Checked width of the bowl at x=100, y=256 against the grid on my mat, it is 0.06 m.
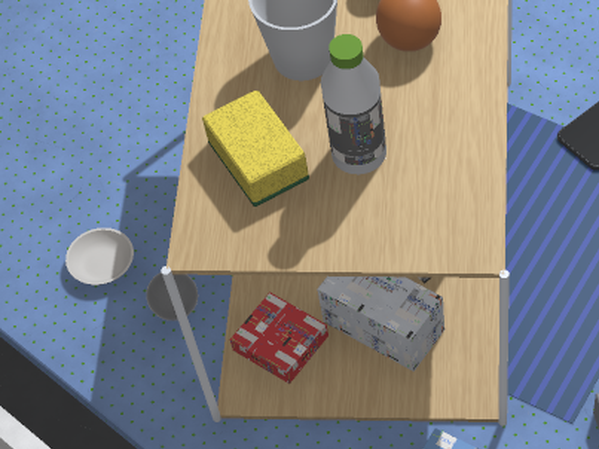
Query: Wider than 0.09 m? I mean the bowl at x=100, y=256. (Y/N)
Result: N.
